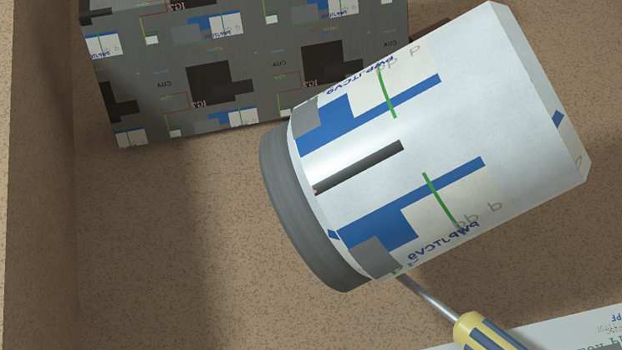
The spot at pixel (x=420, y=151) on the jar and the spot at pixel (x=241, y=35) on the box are 0.197 meters apart.
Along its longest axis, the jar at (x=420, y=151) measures 0.122 meters.
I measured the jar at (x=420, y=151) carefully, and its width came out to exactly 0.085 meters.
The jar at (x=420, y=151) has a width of 0.085 meters.
